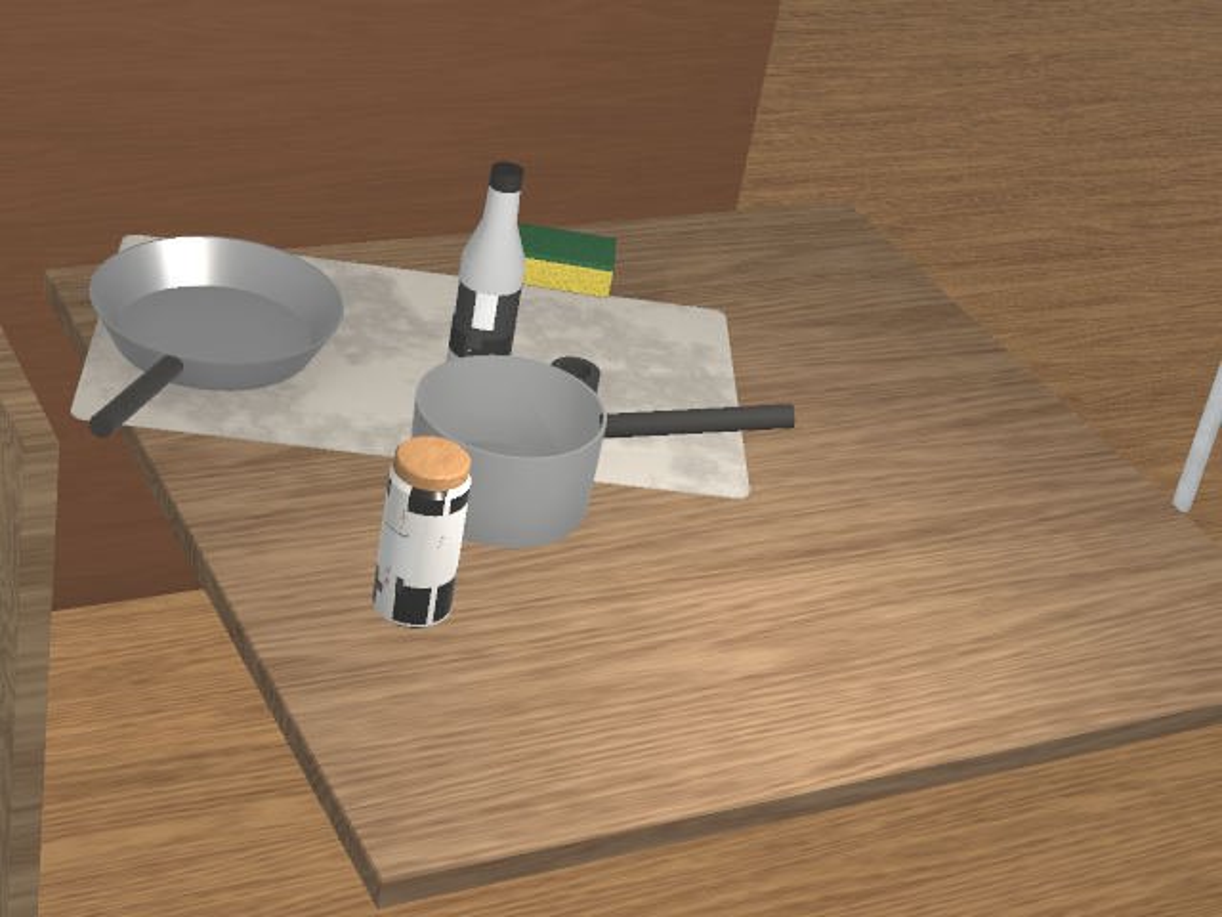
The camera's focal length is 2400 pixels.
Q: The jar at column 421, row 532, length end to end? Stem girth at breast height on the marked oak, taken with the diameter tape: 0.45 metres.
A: about 0.16 metres
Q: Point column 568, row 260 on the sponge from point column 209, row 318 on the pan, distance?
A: about 0.38 metres
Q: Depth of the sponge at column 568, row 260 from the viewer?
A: about 2.48 metres
